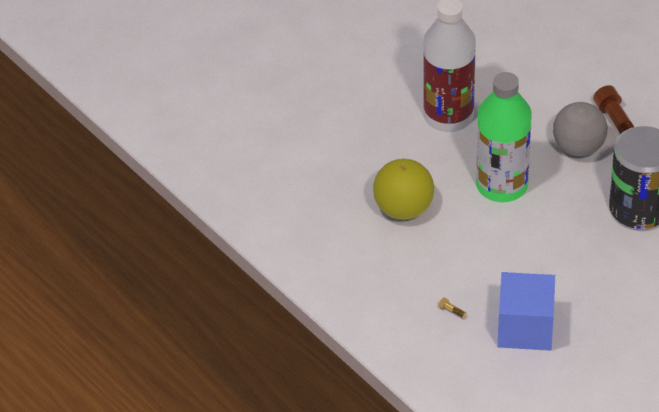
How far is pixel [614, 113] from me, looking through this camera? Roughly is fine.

approximately 3.1 m

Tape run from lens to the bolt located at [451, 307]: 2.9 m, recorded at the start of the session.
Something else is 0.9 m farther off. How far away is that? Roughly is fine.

3.8 m

